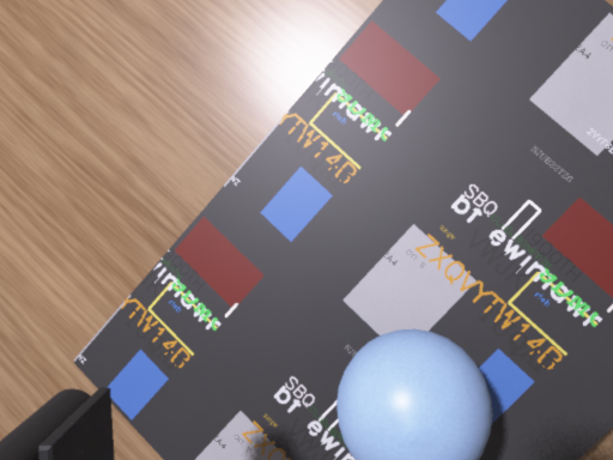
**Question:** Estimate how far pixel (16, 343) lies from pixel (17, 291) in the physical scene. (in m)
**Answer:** 0.021 m

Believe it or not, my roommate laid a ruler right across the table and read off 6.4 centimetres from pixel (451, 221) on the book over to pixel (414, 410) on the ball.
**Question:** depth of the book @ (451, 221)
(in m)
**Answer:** 0.156 m

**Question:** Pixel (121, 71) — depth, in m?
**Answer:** 0.201 m

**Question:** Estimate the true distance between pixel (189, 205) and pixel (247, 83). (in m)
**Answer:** 0.051 m

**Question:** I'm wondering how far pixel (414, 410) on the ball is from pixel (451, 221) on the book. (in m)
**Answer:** 0.064 m

